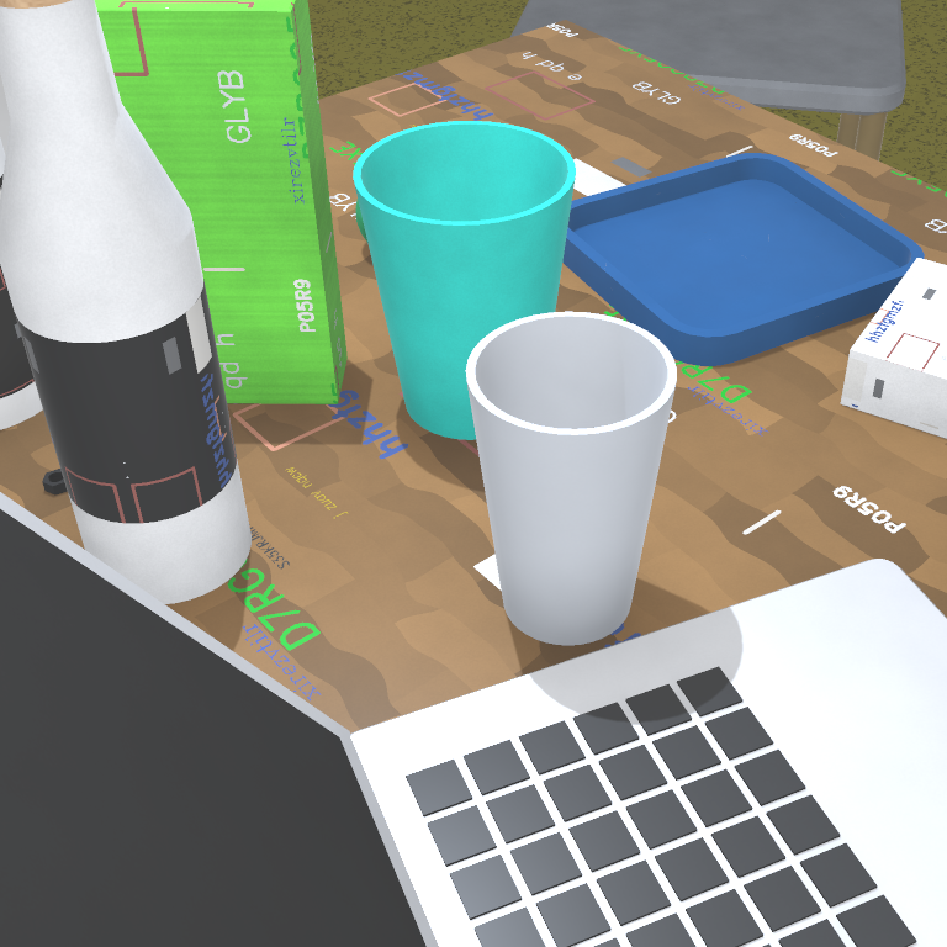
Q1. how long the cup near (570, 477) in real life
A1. 114mm

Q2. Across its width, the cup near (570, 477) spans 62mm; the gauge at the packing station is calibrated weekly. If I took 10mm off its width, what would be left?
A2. 52mm

